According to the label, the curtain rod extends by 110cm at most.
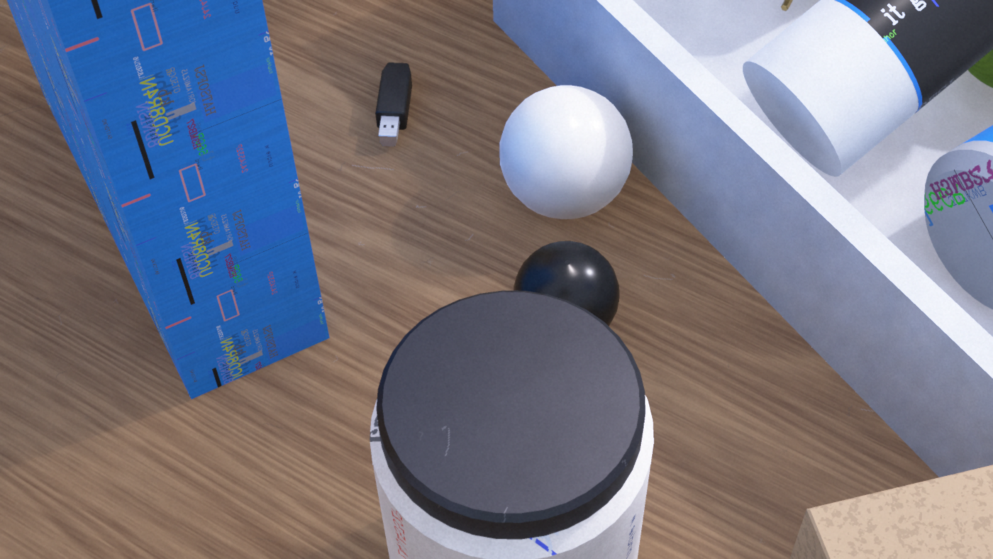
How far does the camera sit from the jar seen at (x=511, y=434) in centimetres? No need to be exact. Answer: 44cm
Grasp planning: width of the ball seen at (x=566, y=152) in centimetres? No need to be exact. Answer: 6cm
